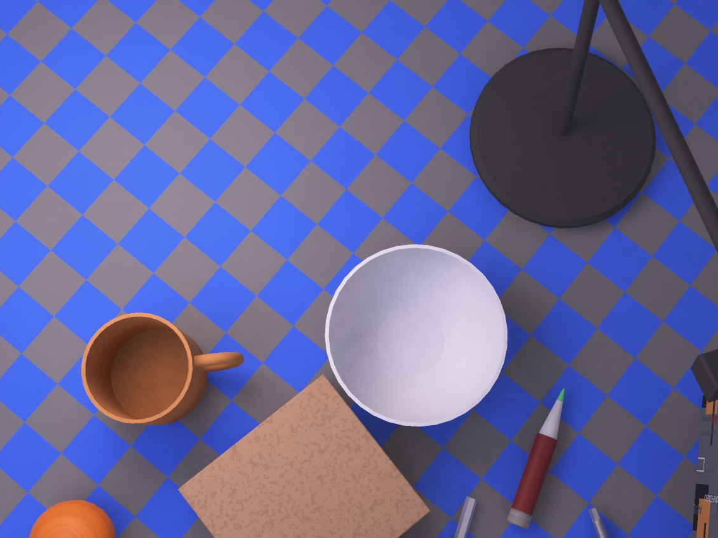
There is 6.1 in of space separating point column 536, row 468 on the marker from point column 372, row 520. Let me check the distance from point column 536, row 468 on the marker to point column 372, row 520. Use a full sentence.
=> In the real scene, point column 536, row 468 on the marker and point column 372, row 520 are separated by 6.1 in, point to point.
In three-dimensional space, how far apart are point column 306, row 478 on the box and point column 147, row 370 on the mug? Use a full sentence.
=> A string stretched from point column 306, row 478 on the box to point column 147, row 370 on the mug would measure 7 in.
